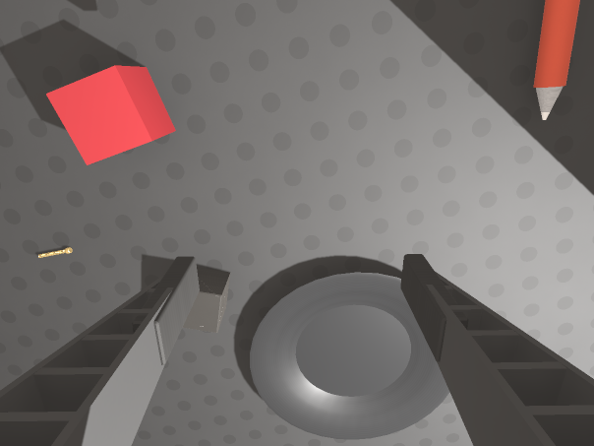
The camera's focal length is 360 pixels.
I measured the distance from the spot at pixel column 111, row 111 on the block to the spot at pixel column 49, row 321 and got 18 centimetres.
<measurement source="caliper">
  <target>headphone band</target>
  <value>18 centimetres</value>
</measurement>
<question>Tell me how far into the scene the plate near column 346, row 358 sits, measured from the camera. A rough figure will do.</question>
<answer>~27 centimetres</answer>
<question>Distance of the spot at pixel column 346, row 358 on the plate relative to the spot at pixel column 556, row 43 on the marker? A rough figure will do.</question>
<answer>~23 centimetres</answer>
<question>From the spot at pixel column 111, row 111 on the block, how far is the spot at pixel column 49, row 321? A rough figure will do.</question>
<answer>18 centimetres</answer>
